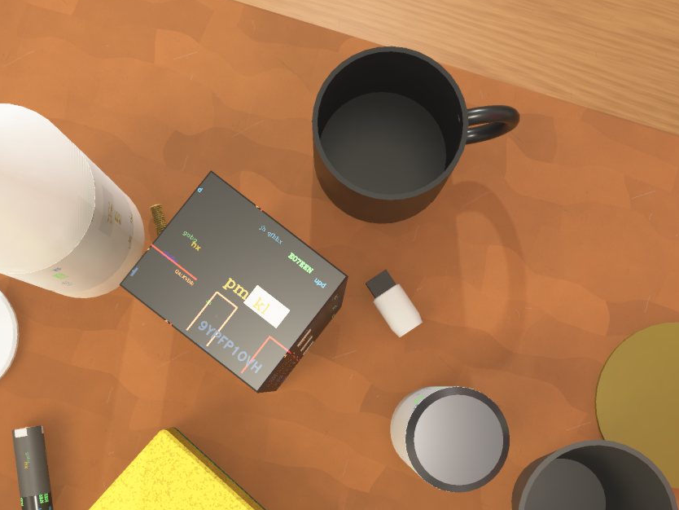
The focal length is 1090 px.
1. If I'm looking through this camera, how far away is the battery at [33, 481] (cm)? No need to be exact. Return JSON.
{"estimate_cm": 65}
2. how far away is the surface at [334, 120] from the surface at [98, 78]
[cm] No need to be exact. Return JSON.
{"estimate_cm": 15}
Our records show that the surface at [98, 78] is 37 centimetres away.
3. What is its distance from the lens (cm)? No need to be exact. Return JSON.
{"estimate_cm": 37}
